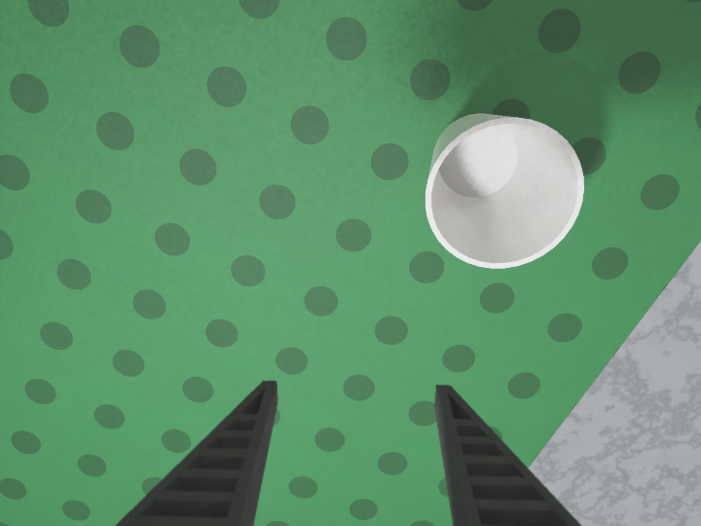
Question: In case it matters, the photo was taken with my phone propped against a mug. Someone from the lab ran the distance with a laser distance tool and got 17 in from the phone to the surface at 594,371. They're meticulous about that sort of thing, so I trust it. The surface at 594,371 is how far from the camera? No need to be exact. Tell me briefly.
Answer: Depth: 17 in.

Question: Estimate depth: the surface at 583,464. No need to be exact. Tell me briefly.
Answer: 51 in.

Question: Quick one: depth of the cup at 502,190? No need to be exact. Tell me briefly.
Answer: That's 15 in.

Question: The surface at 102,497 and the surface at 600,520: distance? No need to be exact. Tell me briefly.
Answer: 48 in

